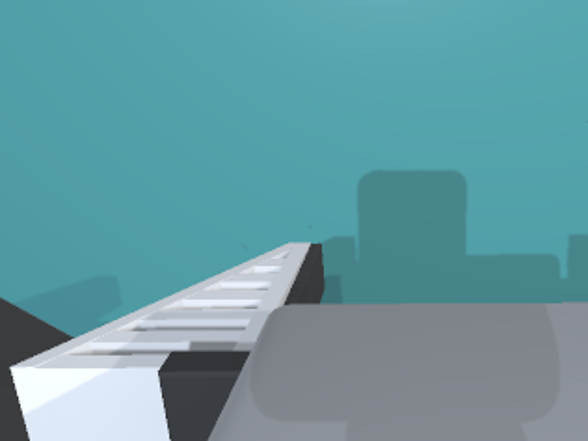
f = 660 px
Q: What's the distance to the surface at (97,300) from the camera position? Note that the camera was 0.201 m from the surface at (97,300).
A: 0.201 m
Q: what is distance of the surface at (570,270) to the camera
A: 0.178 m
